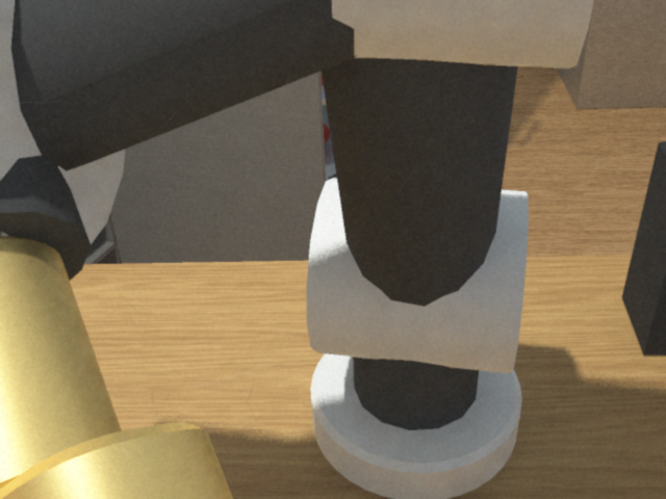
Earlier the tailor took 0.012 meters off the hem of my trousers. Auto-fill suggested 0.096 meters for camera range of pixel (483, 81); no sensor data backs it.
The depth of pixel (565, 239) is 1.868 meters.
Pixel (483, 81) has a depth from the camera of 0.293 meters.
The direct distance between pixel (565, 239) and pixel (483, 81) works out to 1.649 meters.
